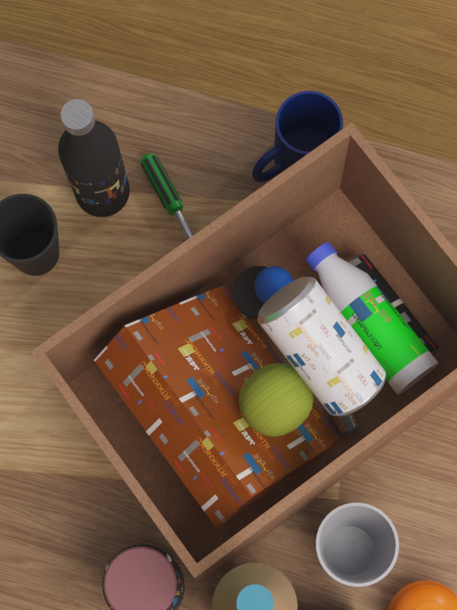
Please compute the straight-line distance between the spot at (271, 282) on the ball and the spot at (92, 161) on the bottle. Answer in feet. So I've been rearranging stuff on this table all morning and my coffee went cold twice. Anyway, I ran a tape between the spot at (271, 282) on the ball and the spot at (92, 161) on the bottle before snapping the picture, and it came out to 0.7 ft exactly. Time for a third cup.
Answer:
Straight line: 0.7 ft.
